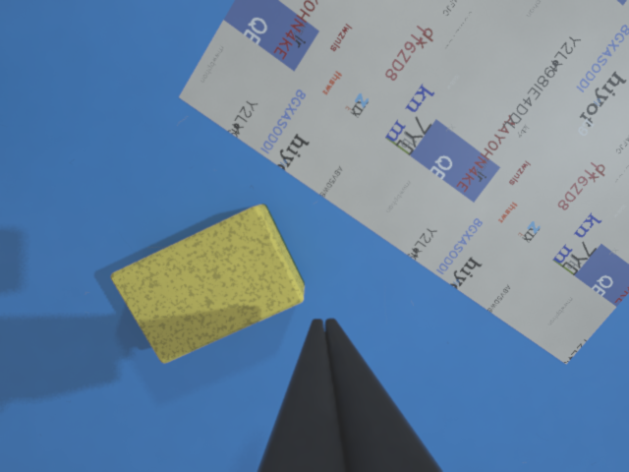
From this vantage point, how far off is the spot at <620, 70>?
16.9 cm
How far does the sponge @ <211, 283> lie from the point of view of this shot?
15.7 cm
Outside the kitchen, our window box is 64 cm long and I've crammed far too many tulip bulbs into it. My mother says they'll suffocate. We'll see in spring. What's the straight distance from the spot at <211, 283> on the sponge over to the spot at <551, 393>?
23.5 cm
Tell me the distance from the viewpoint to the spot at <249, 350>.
19.5 cm
